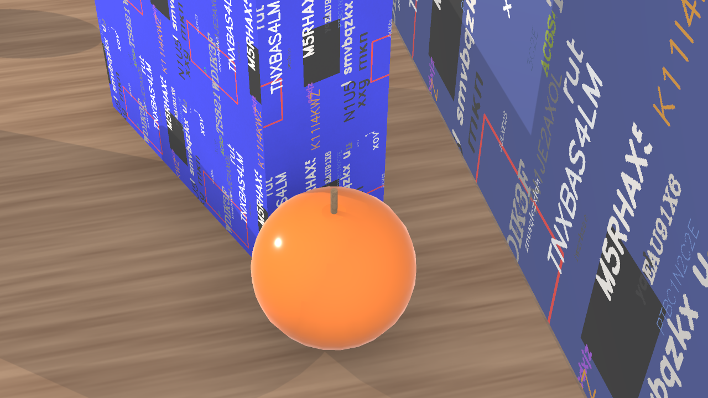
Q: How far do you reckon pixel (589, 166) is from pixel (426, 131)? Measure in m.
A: 0.079 meters.
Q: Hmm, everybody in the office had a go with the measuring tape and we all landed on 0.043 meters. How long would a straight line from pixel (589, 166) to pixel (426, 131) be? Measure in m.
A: 0.043 meters.
